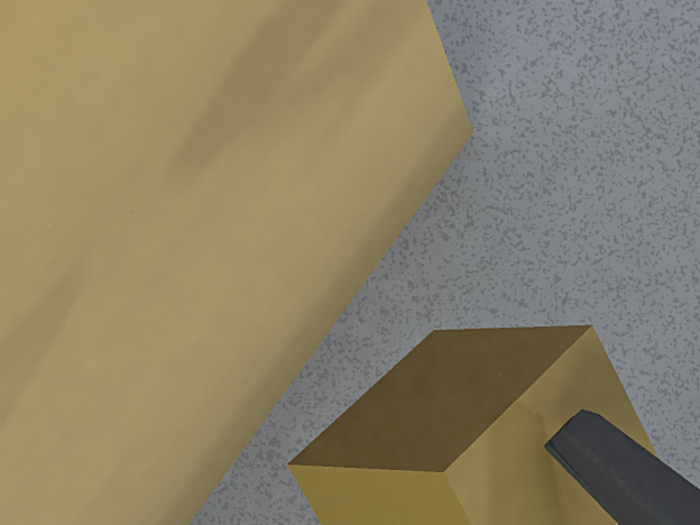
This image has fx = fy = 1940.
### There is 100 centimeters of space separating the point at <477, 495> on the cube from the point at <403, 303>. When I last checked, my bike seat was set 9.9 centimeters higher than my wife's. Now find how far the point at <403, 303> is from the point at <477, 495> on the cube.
100 centimeters

